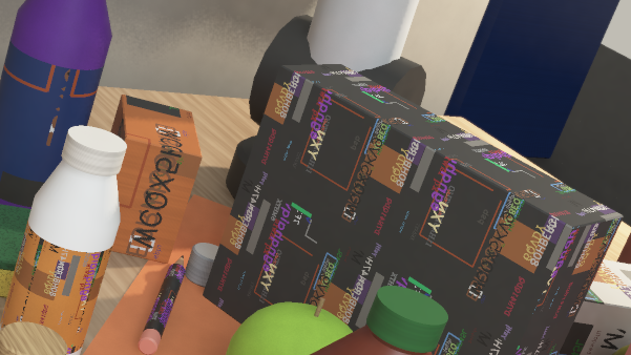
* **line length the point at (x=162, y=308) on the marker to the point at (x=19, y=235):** 9.4 cm
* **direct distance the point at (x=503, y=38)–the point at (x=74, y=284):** 319.4 cm
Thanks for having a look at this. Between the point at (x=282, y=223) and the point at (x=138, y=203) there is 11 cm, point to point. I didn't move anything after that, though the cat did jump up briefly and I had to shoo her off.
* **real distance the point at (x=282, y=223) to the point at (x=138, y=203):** 11 cm
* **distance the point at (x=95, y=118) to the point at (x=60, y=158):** 24.9 cm
